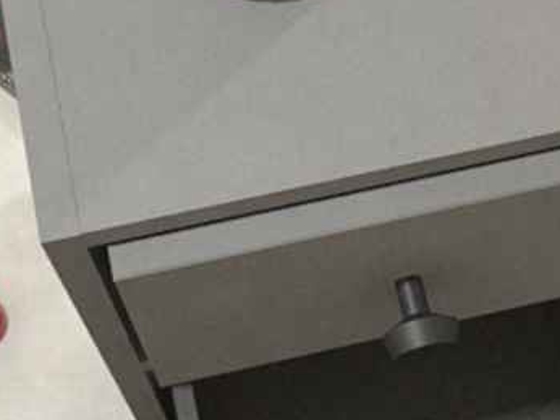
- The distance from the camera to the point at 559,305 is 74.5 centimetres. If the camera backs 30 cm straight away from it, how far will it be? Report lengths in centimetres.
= 104.5
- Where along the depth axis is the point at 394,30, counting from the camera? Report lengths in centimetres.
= 50.9
